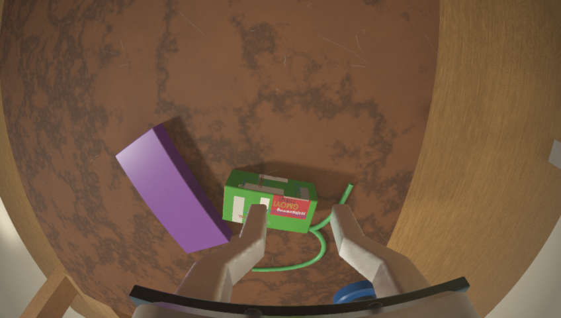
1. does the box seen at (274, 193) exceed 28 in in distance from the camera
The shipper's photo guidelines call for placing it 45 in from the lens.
no
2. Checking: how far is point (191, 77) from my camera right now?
about 8 in
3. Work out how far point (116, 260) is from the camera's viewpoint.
about 12 in
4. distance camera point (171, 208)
about 9 in
